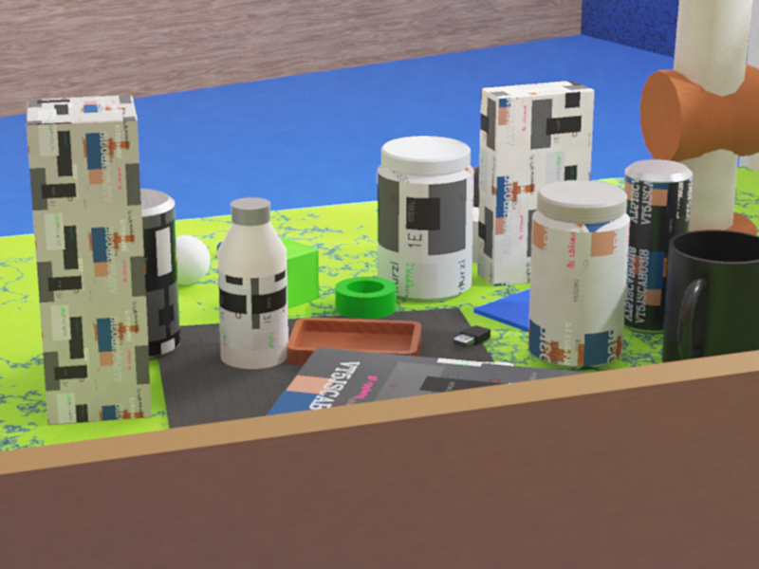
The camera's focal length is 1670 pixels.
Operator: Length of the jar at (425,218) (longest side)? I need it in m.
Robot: 0.14 metres
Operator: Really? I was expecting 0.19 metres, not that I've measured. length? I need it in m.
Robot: 0.14 metres
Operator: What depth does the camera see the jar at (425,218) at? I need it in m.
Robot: 1.39 metres
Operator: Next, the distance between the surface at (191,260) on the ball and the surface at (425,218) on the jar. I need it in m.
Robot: 0.21 metres
